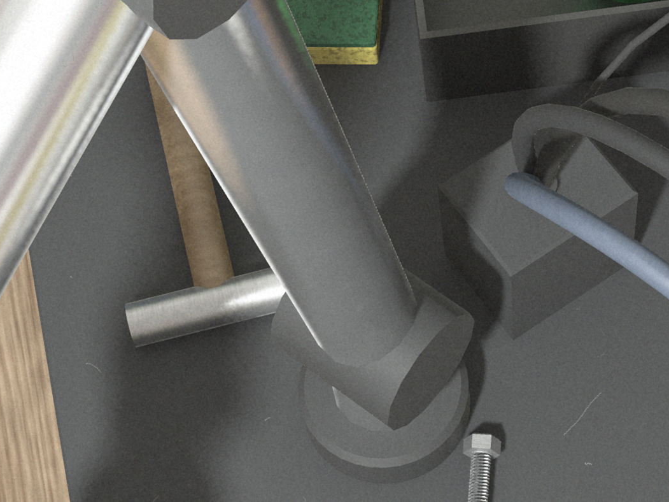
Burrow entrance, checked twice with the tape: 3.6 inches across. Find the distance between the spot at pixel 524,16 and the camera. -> 52 inches
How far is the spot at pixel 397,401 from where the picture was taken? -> 42.6 inches
